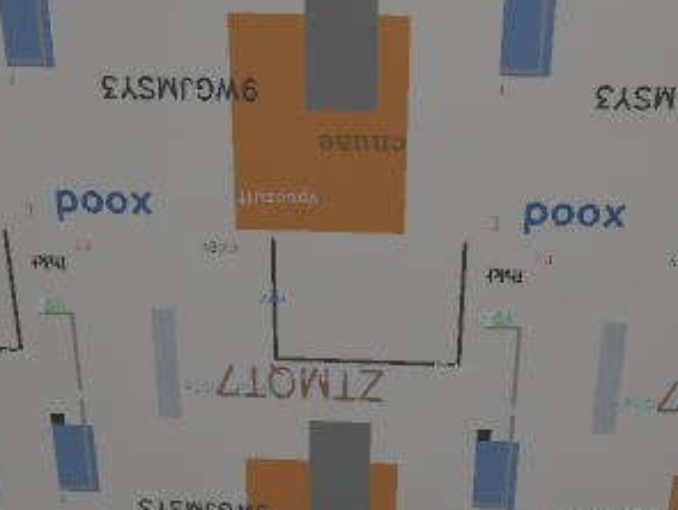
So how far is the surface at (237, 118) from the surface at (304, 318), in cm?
3.7 cm.
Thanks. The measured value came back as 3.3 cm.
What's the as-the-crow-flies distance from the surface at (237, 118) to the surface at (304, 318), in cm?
3.3 cm.
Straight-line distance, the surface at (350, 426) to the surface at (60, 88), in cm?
7 cm.
